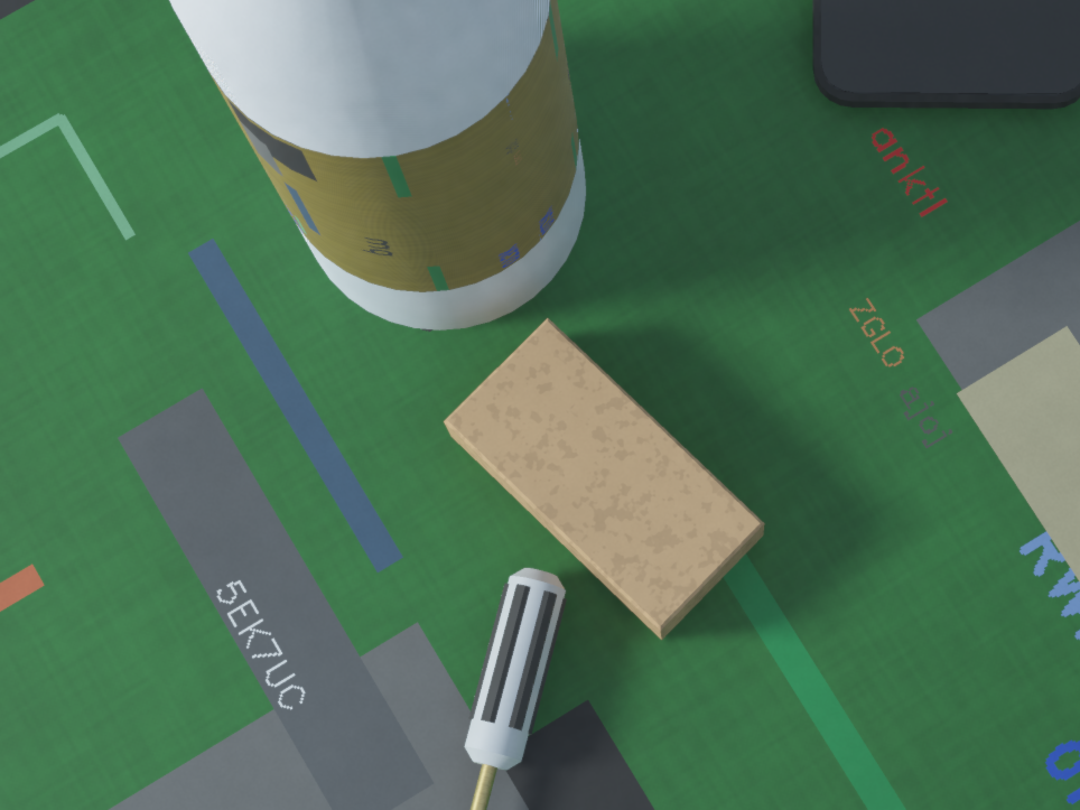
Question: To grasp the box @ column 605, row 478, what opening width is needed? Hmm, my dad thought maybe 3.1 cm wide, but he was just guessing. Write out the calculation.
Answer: Depth ≈ 64.7 cm
Edges: (551, 532), (657, 422)
Apparent span = sqrt((657 - 551)^2 + (532 - 422)^2) = 153 px
Focal length ≈ 2570 px
Real span = depth * apparent span / focal length = 64.7 * 153 / 2570 = 3.9 cm
